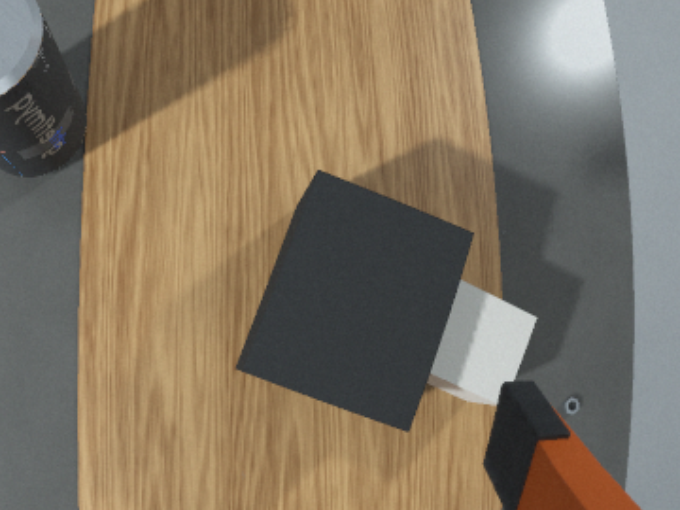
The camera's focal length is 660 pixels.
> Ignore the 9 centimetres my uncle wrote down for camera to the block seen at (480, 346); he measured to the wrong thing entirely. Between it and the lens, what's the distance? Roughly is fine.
The camera sees the block seen at (480, 346) at a depth of 33 centimetres.
